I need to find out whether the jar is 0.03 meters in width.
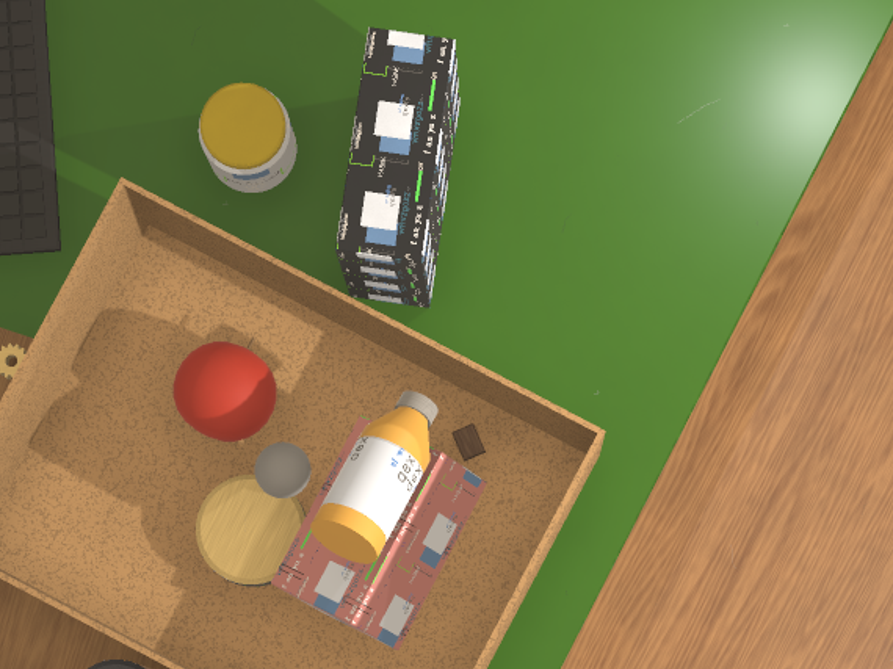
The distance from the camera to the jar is 2.49 meters.
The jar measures 0.07 meters across.
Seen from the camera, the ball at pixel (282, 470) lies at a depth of 2.49 meters.
